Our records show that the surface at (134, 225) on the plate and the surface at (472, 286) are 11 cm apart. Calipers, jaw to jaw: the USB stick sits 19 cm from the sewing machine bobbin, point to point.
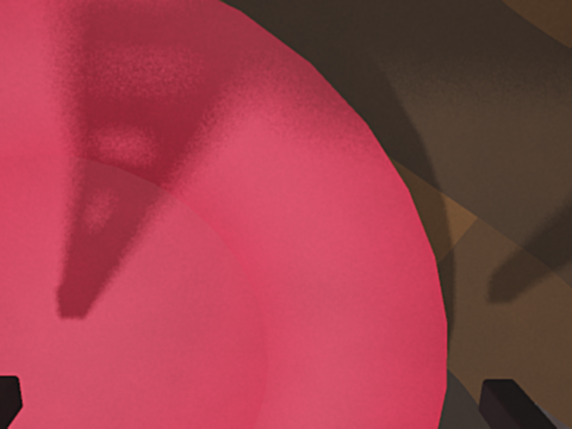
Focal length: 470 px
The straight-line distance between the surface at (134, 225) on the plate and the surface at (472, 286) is 11 cm.
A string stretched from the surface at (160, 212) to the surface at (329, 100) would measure 6 cm.
